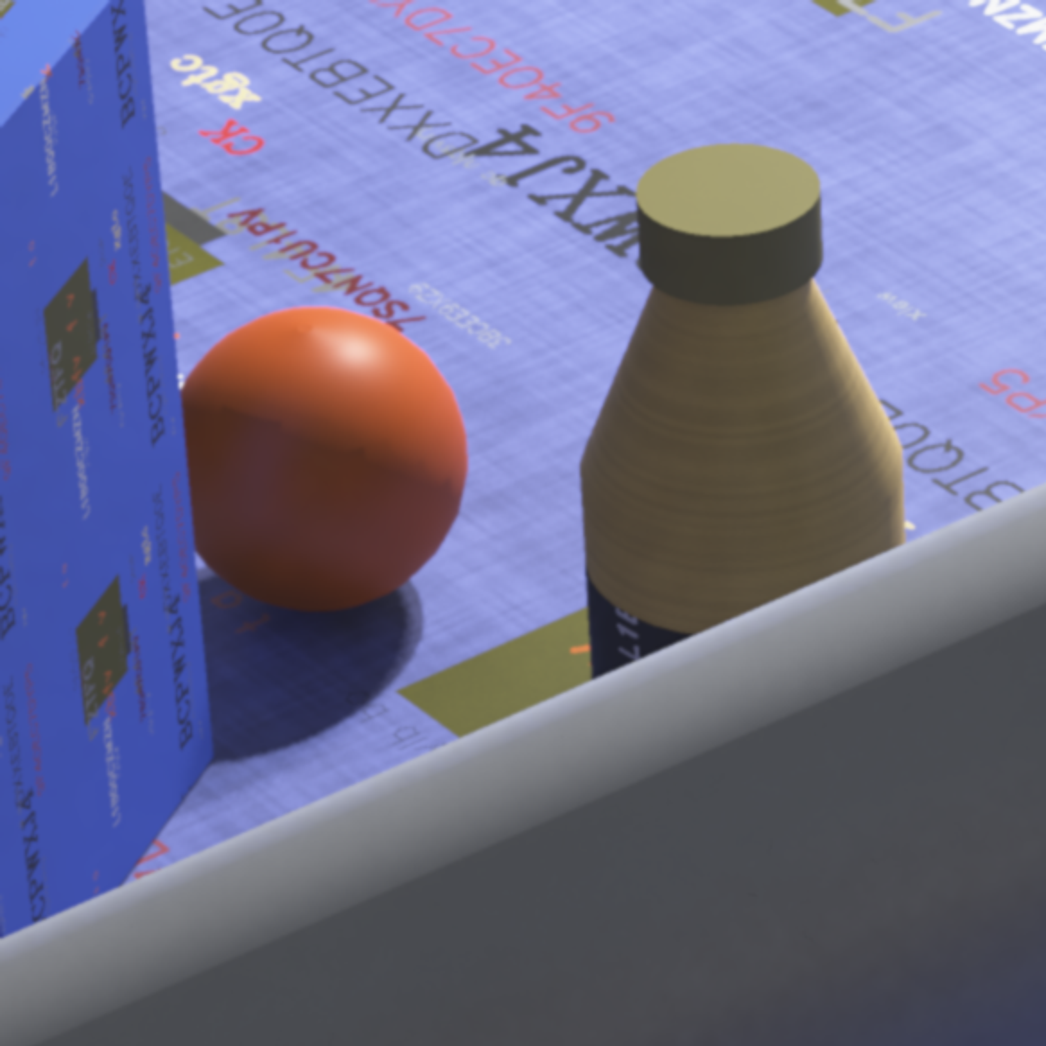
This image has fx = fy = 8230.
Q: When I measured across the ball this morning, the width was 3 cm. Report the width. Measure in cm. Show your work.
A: Real size = 3.0 cm, as given
There's nothing to calculate: the width is 3.0 cm.
